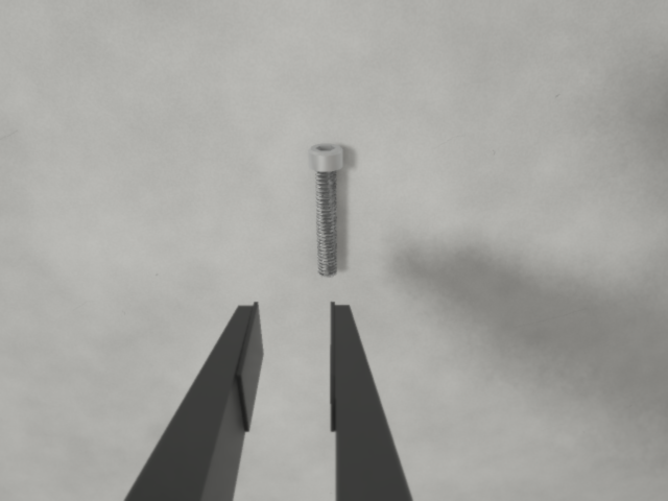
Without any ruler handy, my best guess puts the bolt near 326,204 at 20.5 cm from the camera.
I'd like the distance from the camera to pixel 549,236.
18.9 cm
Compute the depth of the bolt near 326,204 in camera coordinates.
17.2 cm
